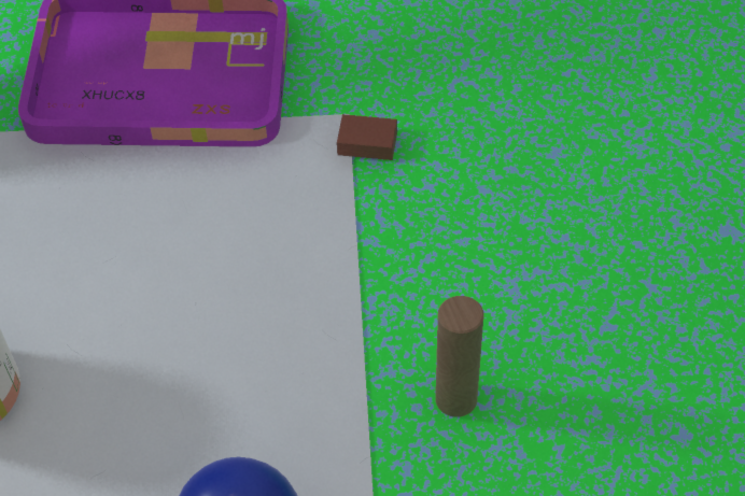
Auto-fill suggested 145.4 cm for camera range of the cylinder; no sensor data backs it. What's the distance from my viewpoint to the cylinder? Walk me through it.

Real size ≈ 2.3 cm
Edge pixels: (437, 354), (480, 358)
Apparent size = √((480 - 437)² + (358 - 354)²) = 43 px
Focal length ≈ 1380 px
Depth = focal length · real size / apparent size = 1380 · 2.3 / 43 = 73.8 cm
